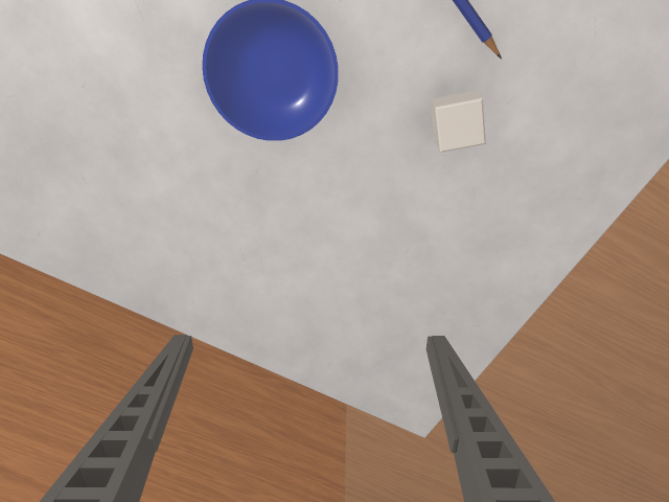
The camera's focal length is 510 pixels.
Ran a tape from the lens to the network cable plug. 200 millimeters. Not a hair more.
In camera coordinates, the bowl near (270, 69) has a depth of 422 millimeters.
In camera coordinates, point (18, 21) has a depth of 415 millimeters.
